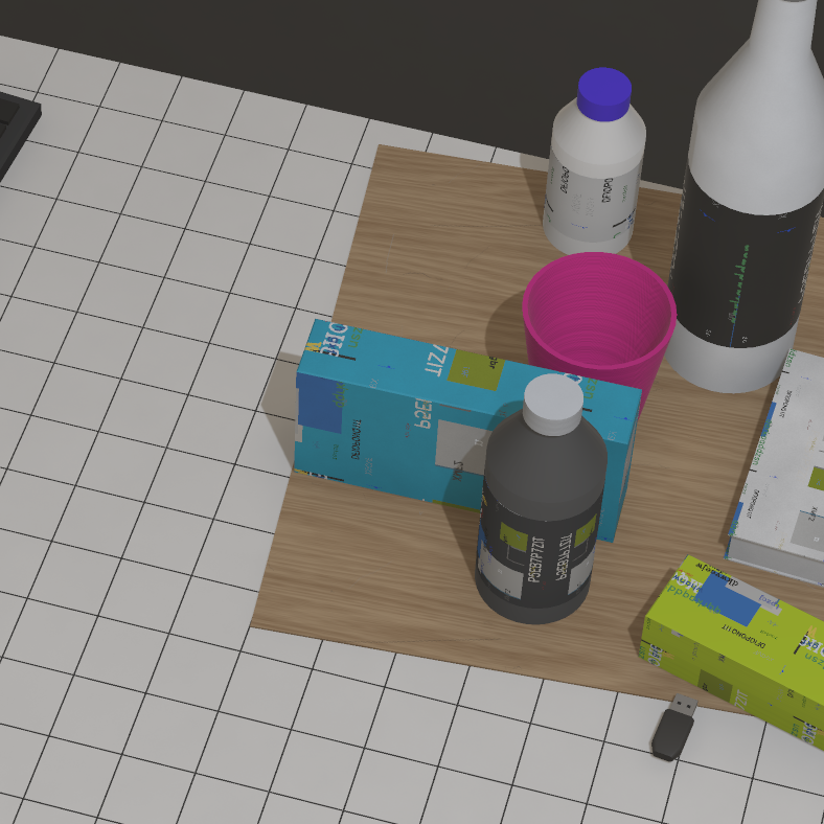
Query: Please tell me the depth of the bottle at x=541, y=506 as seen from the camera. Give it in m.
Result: 1.66 m.
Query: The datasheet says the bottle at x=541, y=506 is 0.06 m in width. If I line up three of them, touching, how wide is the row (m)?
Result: 0.18 m.
